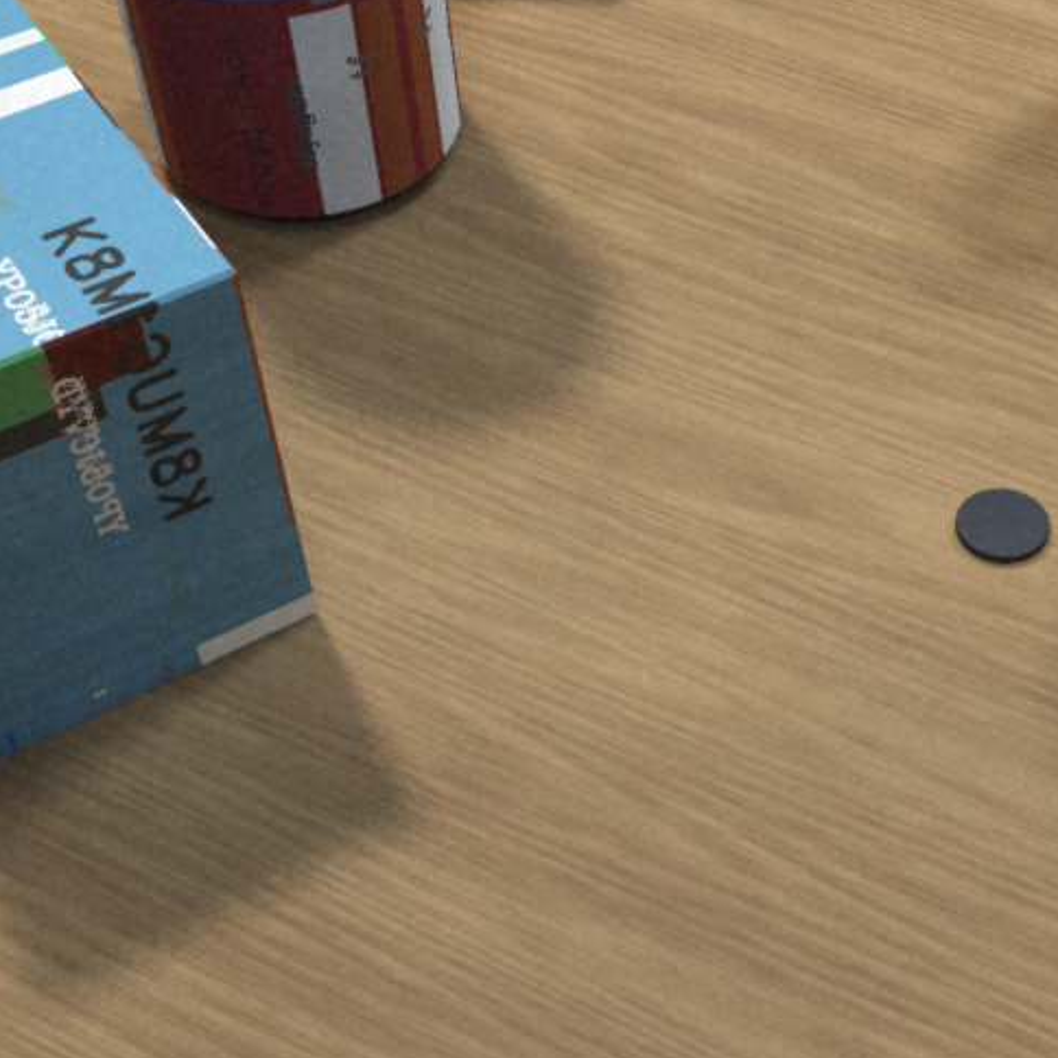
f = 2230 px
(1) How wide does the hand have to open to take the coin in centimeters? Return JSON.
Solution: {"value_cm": 1.7}
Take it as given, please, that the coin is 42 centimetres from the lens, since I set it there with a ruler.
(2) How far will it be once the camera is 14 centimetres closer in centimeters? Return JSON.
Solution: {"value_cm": 28}
